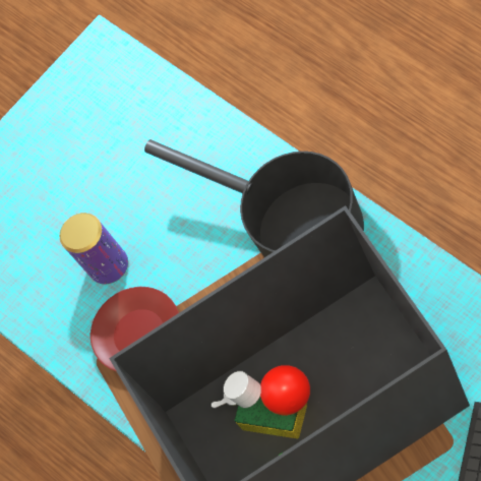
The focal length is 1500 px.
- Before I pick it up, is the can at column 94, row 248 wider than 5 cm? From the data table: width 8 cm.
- yes
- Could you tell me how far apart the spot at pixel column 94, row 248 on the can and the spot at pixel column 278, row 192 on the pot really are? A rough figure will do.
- around 36 cm
